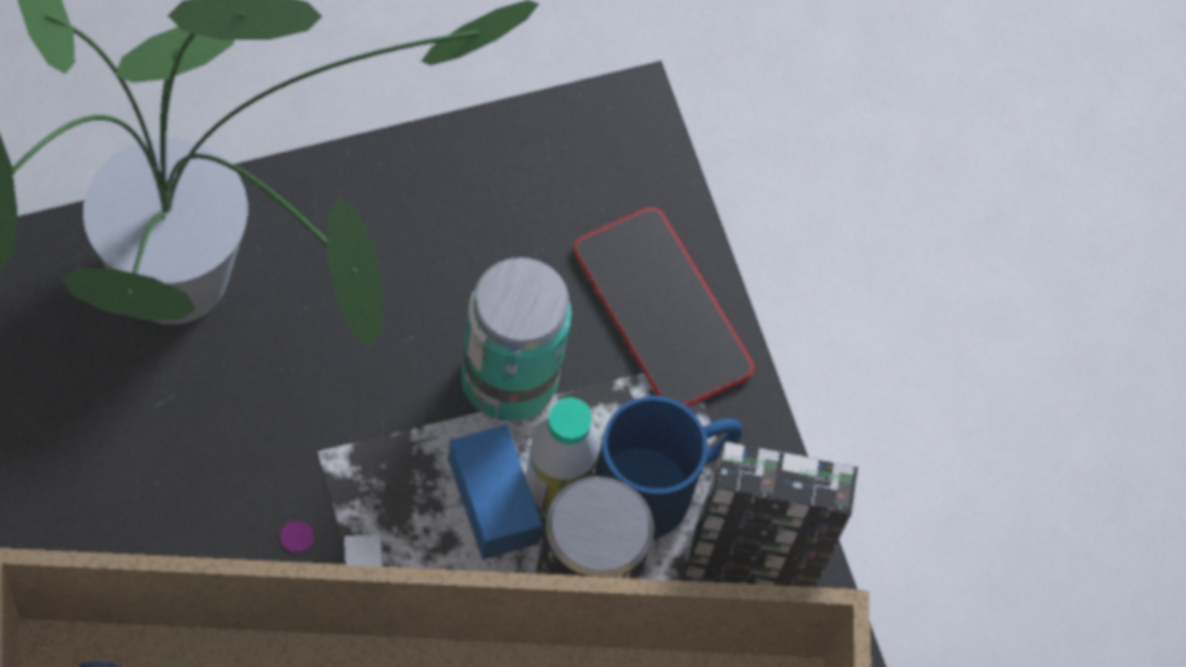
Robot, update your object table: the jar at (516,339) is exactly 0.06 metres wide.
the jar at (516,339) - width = 0.06 metres
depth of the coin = 1.68 metres
